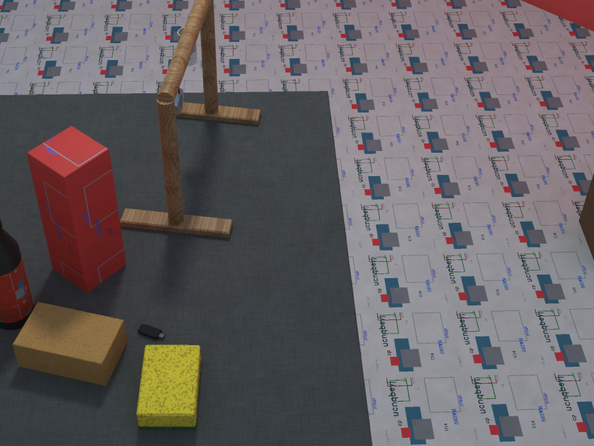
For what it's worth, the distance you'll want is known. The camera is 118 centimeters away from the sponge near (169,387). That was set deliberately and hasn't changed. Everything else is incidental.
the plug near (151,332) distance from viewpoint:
128 centimeters.
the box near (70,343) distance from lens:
121 centimeters.
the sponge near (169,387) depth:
118 centimeters.
